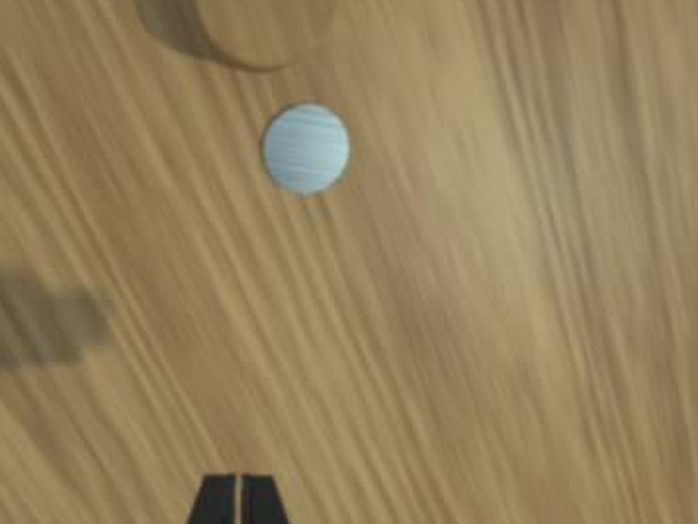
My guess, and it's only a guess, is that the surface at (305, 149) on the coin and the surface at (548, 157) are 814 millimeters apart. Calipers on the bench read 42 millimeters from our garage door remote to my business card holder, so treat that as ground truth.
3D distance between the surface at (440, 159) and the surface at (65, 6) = 117 millimeters.
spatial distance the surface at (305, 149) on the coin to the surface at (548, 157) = 75 millimeters.
